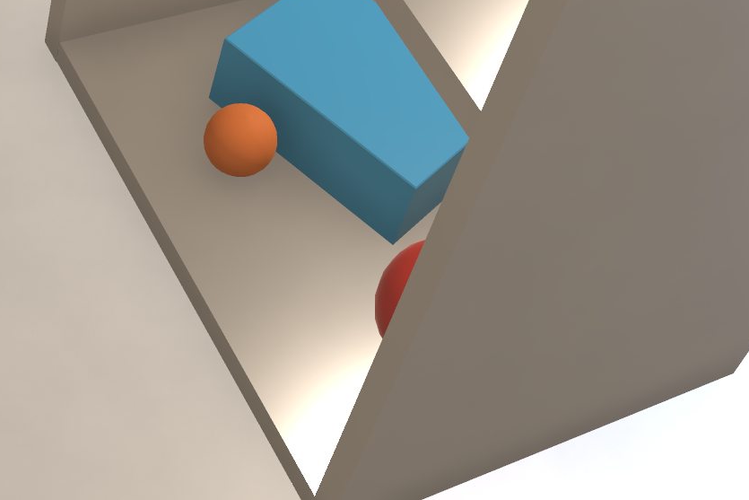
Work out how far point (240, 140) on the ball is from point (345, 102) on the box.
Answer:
around 65 millimeters
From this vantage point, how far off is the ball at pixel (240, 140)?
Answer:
around 1062 millimeters
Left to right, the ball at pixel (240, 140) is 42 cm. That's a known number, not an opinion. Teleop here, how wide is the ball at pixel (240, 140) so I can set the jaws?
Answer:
It looks closer to 42 millimeters, so I'd double-check that 42 cm.
